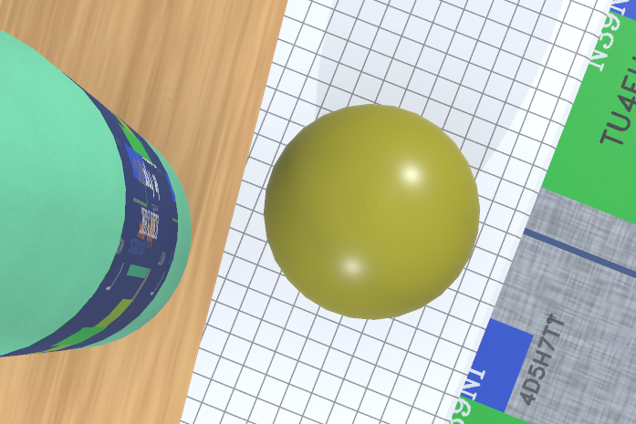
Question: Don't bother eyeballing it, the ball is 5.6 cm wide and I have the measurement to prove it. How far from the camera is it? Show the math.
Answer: True size: about 5.6 cm (as stated)
Opposite edges: (269, 177), (474, 245)
Size in pixels = sqrt((474 - 269)^2 + (245 - 177)^2) = 216 px
Focal length: about 1660 px
Distance = focal length * true size / size in pixels = 1660 * 5.6 / 216 = 43.0 cm
